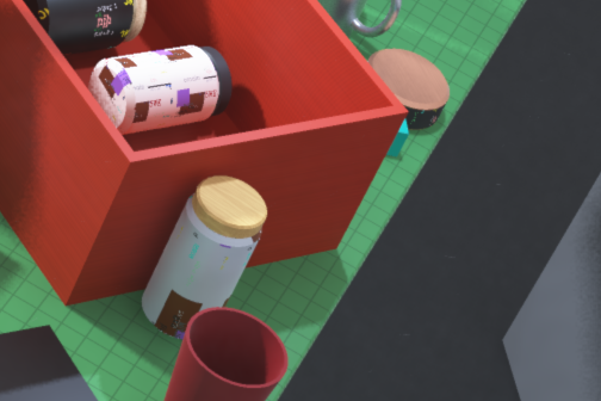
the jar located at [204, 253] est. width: 0.07 m
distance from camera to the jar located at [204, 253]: 2.47 m
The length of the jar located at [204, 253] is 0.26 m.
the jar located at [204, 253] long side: 0.26 m
